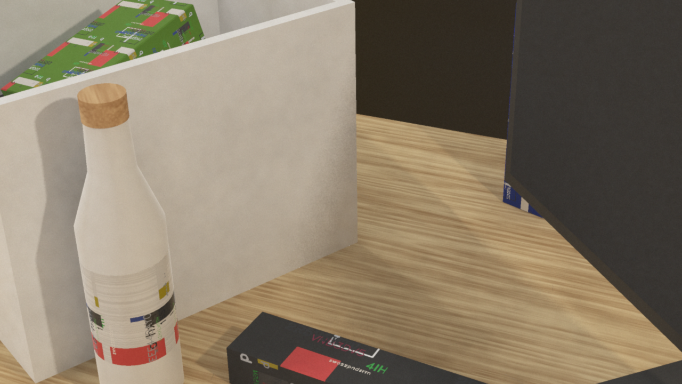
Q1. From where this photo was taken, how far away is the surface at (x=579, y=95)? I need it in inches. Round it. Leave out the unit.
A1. 29

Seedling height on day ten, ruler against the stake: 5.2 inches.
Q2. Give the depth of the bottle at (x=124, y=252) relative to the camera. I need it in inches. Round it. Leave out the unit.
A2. 27

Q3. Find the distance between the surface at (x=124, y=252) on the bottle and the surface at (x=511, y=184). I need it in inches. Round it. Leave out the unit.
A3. 13

